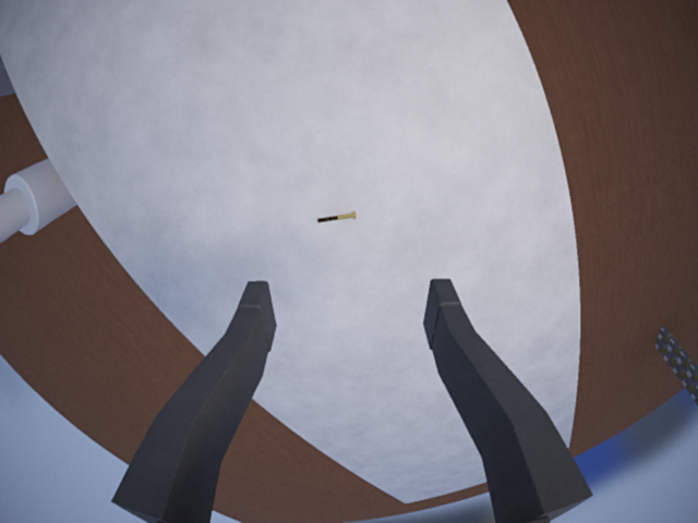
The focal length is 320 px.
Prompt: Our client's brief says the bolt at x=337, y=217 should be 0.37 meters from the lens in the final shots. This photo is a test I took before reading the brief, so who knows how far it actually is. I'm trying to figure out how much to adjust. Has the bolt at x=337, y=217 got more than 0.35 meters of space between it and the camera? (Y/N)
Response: N

